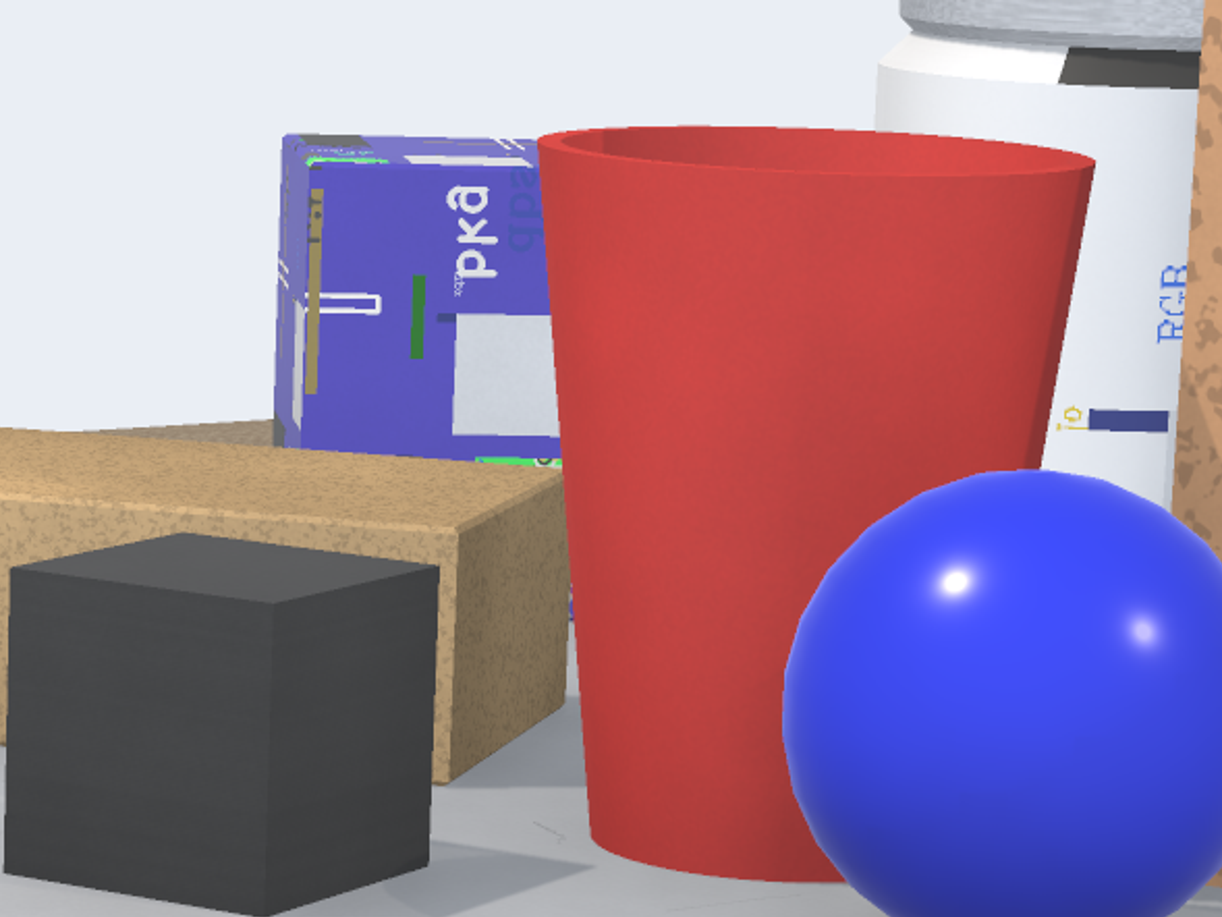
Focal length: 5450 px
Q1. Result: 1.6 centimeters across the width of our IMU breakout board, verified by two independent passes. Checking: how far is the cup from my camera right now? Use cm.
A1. 65.4

